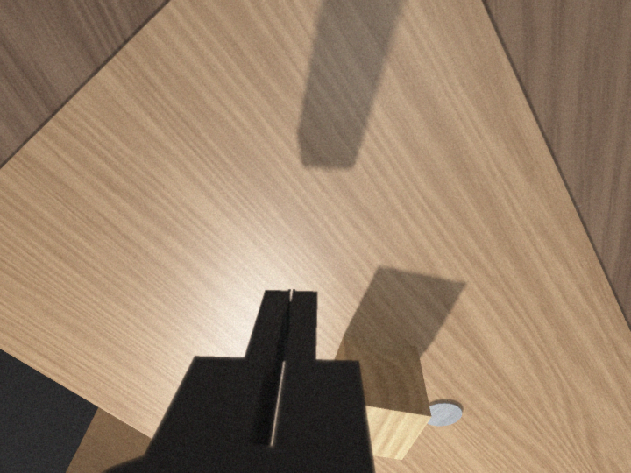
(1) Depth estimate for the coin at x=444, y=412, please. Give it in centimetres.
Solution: Roughly 26.4 centimeters
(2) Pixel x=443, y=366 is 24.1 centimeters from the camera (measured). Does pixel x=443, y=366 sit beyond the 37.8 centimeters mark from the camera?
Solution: No
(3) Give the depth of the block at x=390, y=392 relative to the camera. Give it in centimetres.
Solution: Roughly 20.4 centimeters
